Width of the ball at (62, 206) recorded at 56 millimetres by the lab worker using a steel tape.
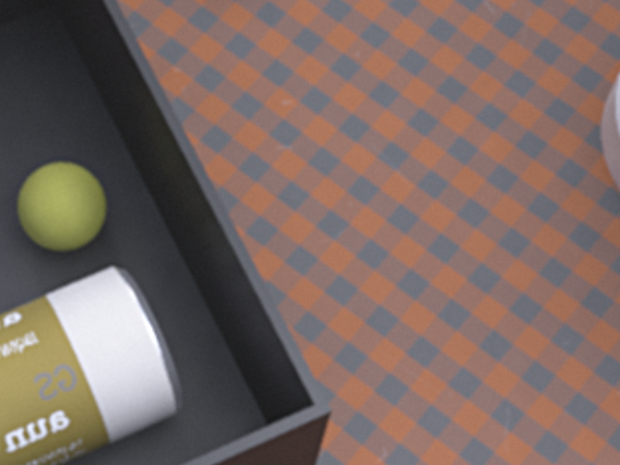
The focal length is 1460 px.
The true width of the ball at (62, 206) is 56 millimetres.
